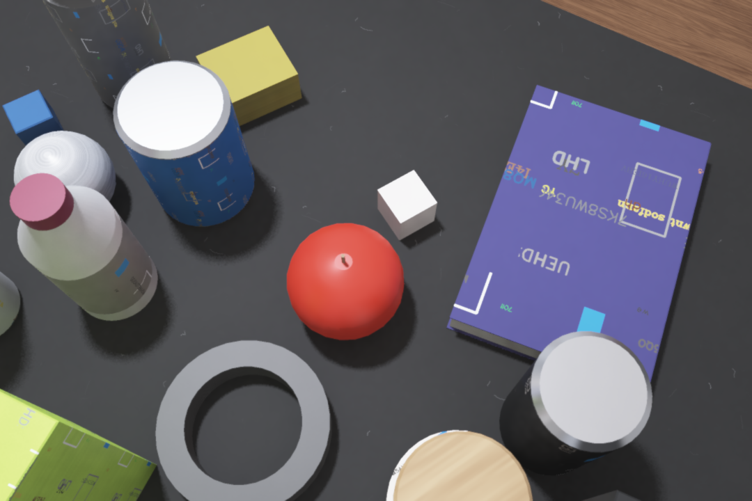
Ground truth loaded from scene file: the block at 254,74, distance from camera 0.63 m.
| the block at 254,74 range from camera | 0.63 m |
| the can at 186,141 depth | 0.51 m |
